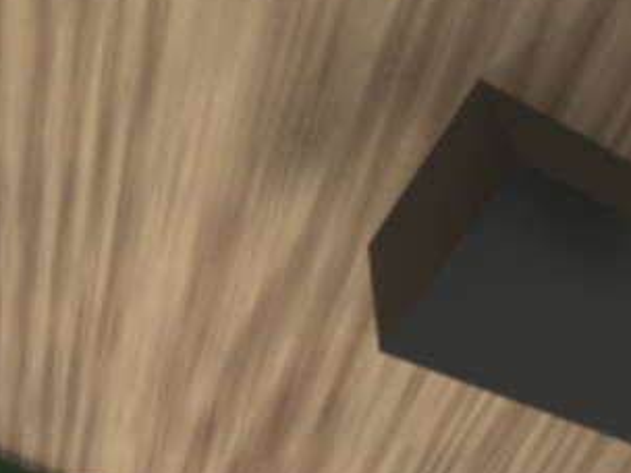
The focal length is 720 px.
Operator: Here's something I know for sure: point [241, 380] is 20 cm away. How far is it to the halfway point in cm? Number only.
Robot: 10
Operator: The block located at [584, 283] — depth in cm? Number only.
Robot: 13.4
